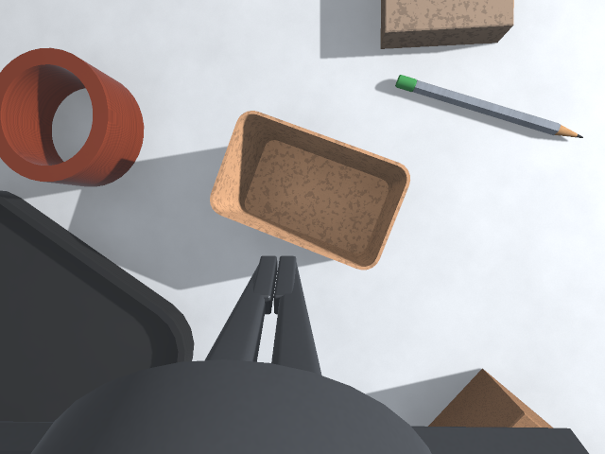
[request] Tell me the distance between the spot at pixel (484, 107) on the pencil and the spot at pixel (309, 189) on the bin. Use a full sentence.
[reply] The direct distance between the spot at pixel (484, 107) on the pencil and the spot at pixel (309, 189) on the bin works out to 0.149 meters.
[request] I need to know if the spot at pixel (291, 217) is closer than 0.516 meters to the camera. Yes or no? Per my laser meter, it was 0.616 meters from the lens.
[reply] no
